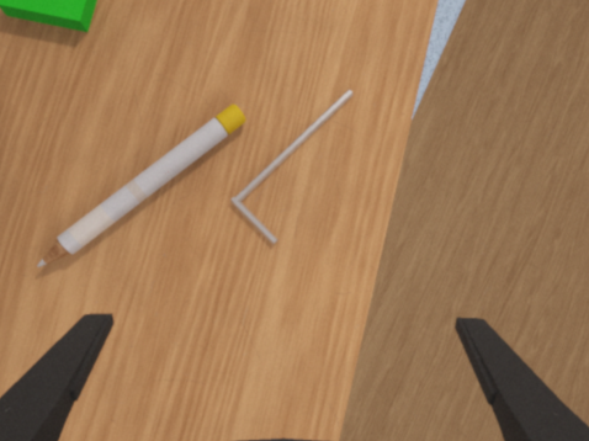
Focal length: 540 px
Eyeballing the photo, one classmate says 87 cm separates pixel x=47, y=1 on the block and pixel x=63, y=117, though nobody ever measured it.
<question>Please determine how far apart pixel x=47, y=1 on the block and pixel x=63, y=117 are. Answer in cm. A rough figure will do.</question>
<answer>6 cm.</answer>
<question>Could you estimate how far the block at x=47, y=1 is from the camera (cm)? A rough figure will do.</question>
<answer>29 cm.</answer>
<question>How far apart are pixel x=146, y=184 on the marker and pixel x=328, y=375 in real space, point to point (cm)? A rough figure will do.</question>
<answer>13 cm.</answer>
